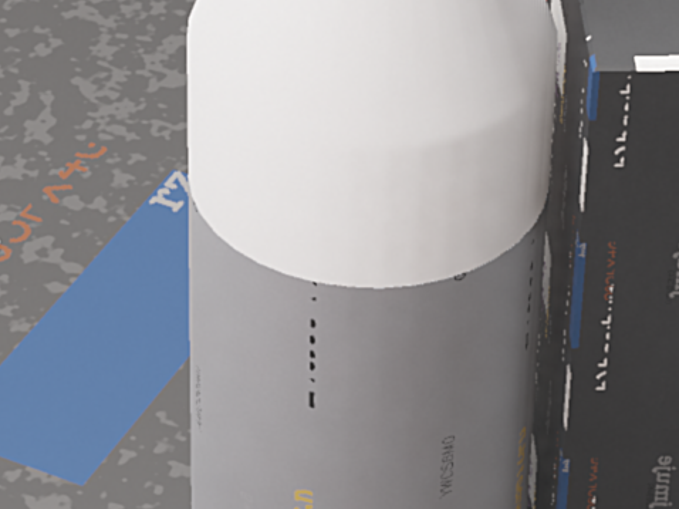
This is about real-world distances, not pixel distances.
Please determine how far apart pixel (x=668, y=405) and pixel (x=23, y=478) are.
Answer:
Measured in 3D, the distance from pixel (x=668, y=405) to pixel (x=23, y=478) is 20.1 cm.
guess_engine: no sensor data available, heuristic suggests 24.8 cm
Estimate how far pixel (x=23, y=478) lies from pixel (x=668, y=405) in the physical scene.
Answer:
The vector from pixel (x=668, y=405) to pixel (x=23, y=478) has a length of 20.1 cm.
